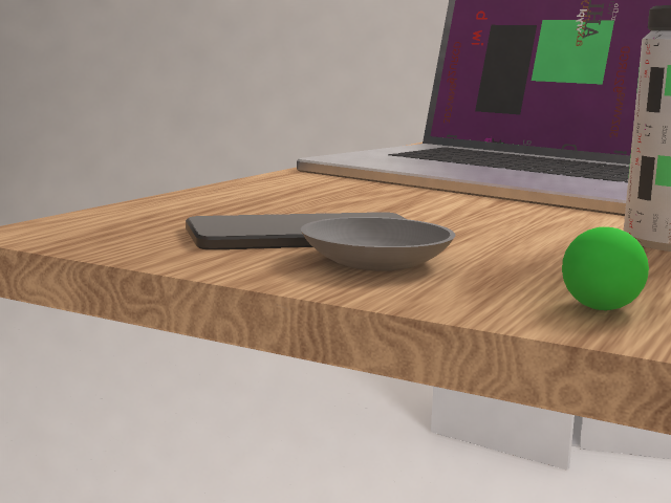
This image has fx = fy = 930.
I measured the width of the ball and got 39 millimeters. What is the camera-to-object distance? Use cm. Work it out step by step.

Actual size ~ 3.9 cm (your figure)
Endpoints: (562, 268), (648, 268)
Apparent size = 648 - 562 = 86 px
Distance from the camera = focal length * actual size / apparent size = 930 * 3.9 / 86 = 42.2 cm
